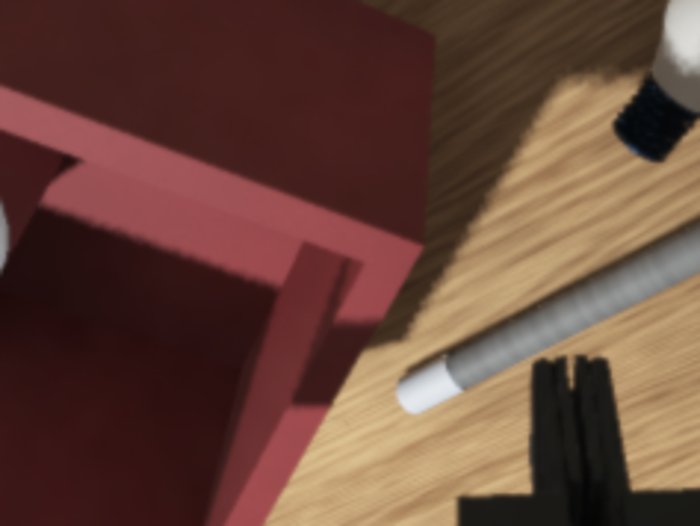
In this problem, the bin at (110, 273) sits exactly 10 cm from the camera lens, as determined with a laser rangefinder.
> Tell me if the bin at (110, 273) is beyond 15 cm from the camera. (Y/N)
N.
